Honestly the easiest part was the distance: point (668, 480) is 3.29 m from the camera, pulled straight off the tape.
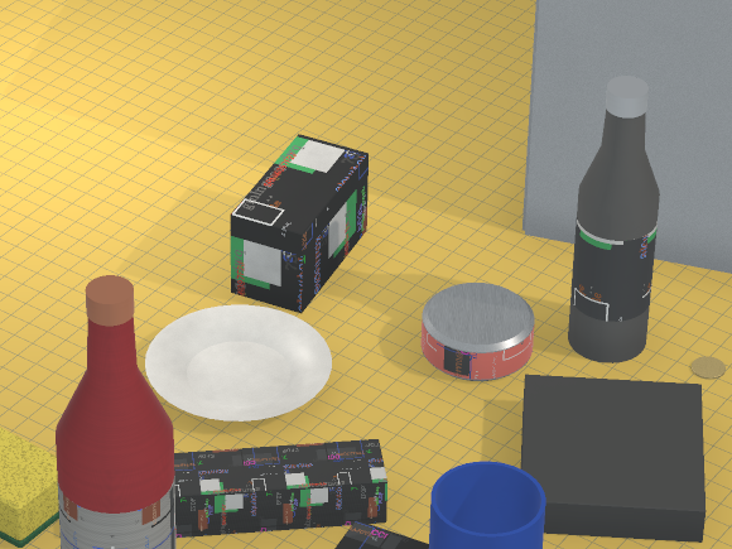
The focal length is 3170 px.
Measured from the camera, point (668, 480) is 3.29 m away.
